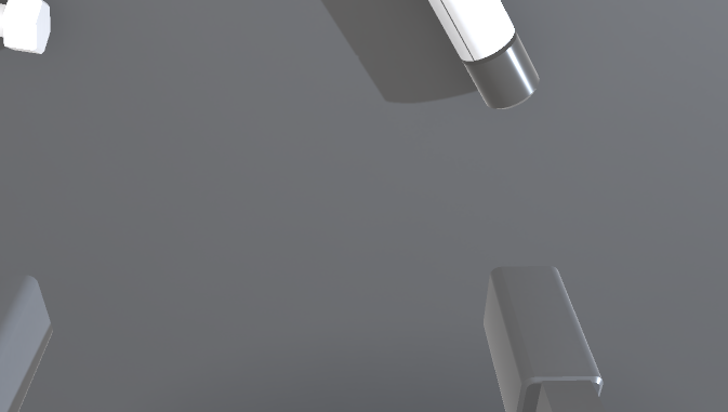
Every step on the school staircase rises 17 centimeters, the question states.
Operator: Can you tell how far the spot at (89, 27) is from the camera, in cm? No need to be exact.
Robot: 14
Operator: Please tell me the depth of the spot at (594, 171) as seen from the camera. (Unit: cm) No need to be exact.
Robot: 16
